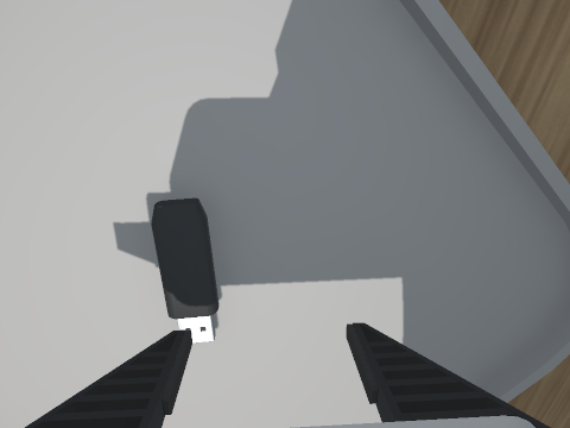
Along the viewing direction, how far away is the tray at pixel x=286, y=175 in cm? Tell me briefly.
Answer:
Somewhere near 12.2 cm.
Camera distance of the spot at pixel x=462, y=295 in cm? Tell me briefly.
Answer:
14.1 cm or so.
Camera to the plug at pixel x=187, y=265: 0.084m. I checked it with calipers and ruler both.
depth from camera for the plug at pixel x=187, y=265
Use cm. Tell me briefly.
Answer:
The depth is 8.4 cm.
